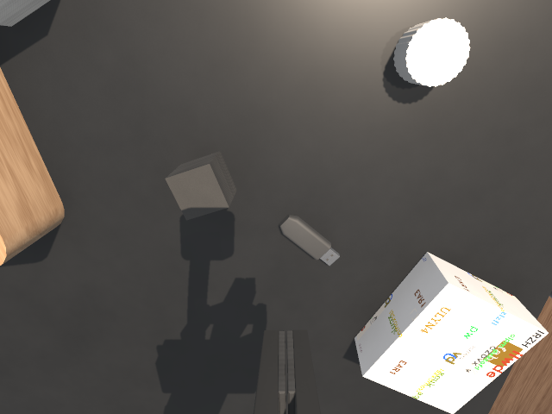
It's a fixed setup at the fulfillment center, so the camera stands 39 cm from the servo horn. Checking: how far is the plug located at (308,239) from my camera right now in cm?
about 25.3 cm

